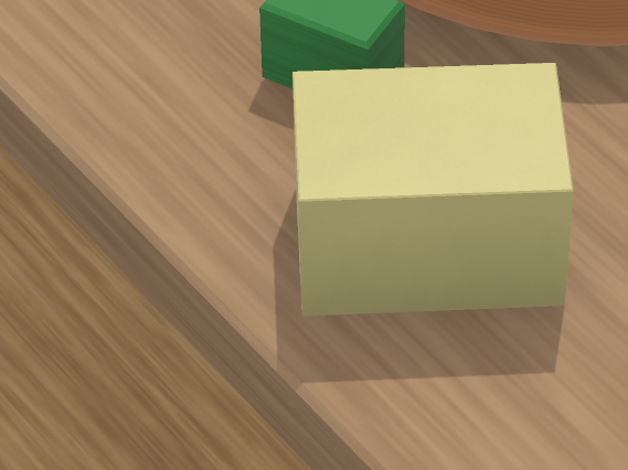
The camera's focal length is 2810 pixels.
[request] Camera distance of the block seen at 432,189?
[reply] About 69cm
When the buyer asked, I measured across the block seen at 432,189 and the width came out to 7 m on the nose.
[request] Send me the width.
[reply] I think there's been a mix-up: it looks like 7cm, not 7 m.
